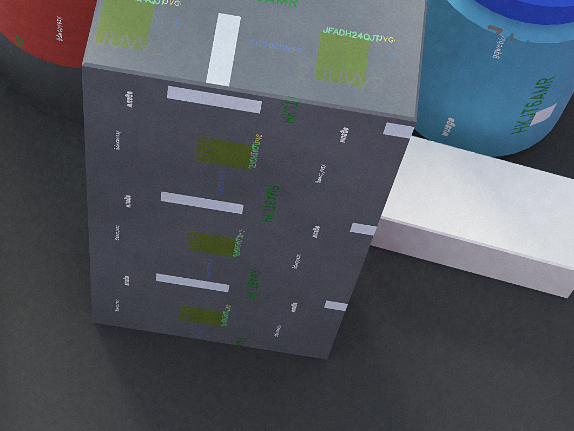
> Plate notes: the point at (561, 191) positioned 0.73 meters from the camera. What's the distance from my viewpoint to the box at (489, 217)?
0.718 meters
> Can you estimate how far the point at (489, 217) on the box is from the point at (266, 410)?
0.156 meters
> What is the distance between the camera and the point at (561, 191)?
0.73 meters
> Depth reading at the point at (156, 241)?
0.608 meters
